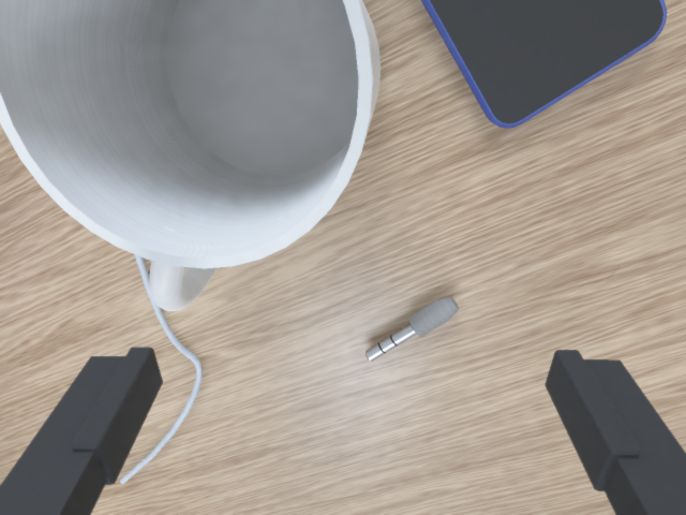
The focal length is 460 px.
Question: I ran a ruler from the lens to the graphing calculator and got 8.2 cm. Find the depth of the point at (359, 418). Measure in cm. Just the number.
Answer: 26.1

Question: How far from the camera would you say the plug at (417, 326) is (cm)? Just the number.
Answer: 22.1

